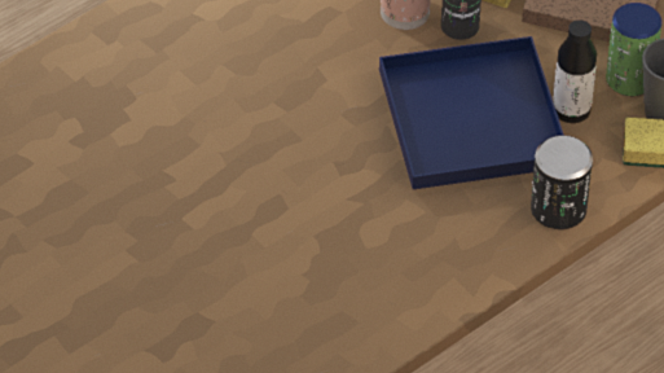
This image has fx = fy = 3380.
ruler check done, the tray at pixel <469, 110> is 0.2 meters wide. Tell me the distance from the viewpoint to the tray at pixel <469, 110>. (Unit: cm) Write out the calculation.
Actual size: about 20.0 cm (given)
Opposite edges: (393, 123), (552, 101)
Size in the image = sqrt((552 - 393)^2 + (123 - 101)^2) = 161 px
Distance from the camera = focal length * actual size / size in the image = 3380 * 20.0 / 161 = 419.9 cm
